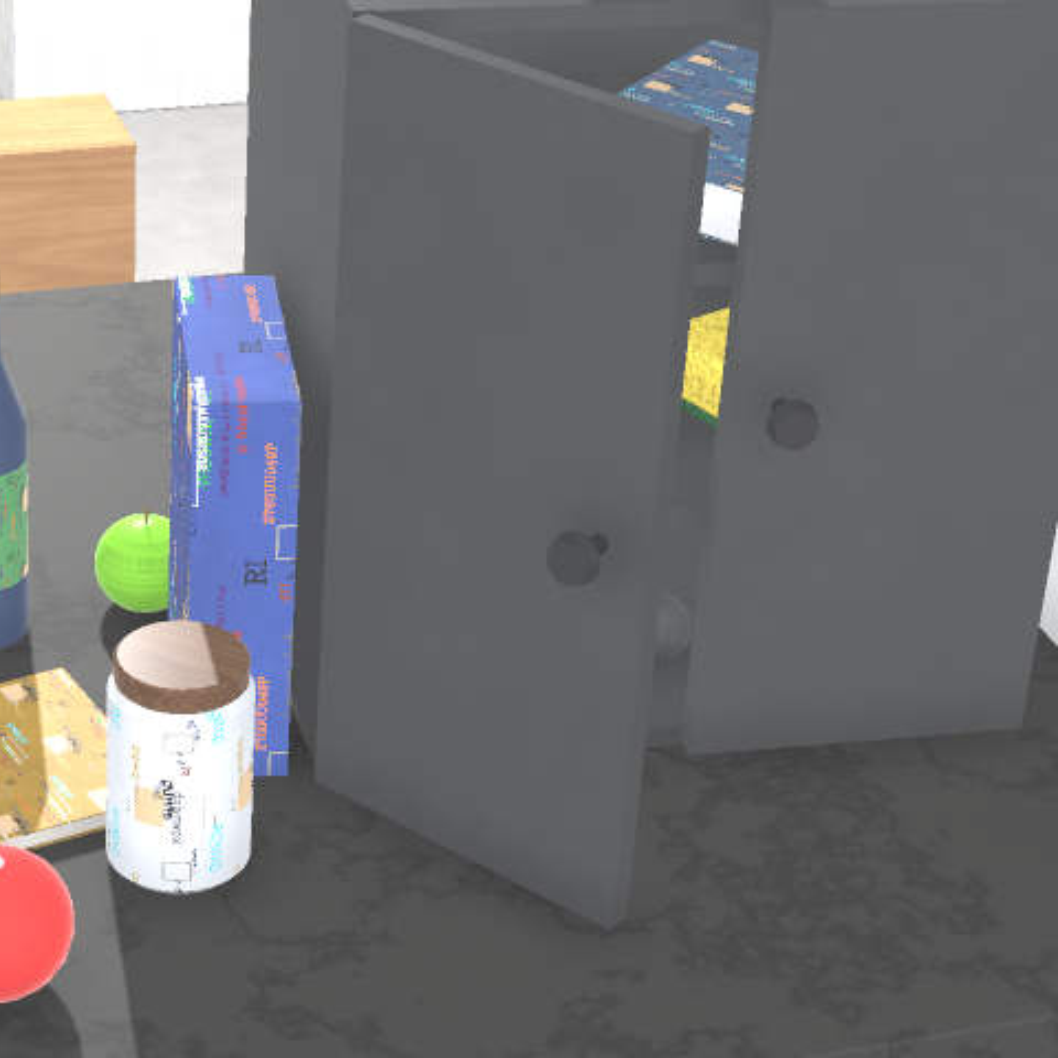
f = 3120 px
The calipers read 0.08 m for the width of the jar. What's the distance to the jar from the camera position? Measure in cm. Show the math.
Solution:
Actual size ≈ 8.0 cm (given)
Edge pixels: (106, 758), (252, 758)
Size in pixels = 252 - 106 = 146 px
Distance from the camera = focal length * actual size / size in pixels = 3120 * 8.0 / 146 = 171.0 cm
